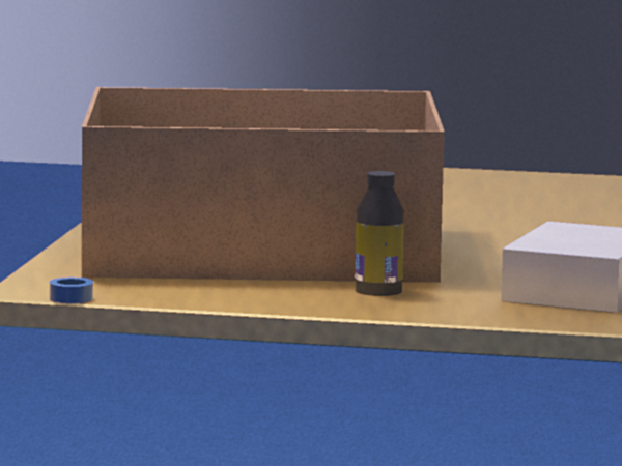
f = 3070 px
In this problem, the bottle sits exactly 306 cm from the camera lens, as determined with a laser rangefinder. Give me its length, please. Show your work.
Distance = 306.0 cm (as stated)
Endpoints: (378, 295), (381, 171)
Apparent size = √((381 - 378)² + (295 - 171)²) = 124 px
Actual size = distance × apparent size / focal length = 306.0 × 124 / 3070 = 12.4 cm
